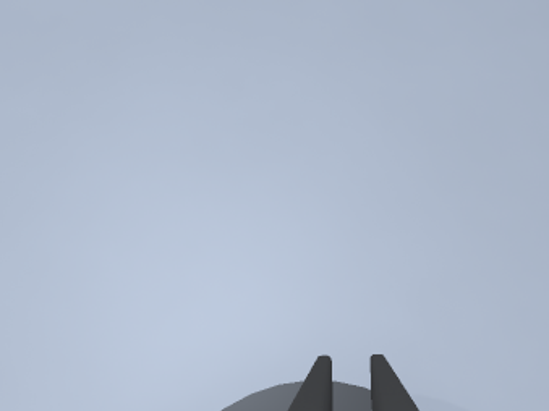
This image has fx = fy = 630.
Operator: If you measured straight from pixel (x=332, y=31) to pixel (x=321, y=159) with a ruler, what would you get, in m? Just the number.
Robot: 0.087
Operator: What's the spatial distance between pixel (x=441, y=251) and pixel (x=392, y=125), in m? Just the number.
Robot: 0.073
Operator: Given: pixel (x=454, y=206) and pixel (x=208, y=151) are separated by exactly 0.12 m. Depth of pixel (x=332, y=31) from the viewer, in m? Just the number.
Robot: 0.34
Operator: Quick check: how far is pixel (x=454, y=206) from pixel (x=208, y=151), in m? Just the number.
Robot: 0.12
